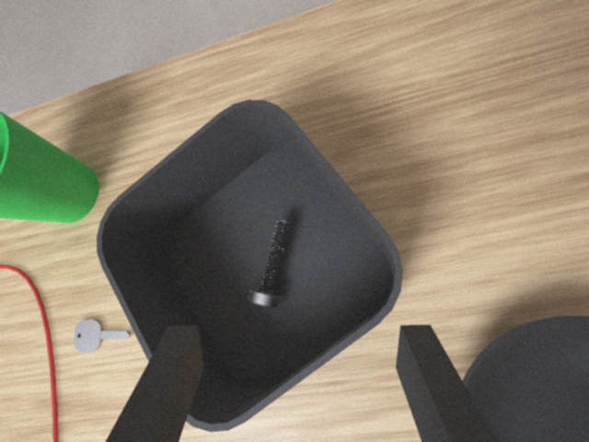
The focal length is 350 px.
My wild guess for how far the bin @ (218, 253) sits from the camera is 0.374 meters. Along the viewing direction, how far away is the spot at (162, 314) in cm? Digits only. 24.7
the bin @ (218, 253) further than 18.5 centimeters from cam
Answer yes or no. yes
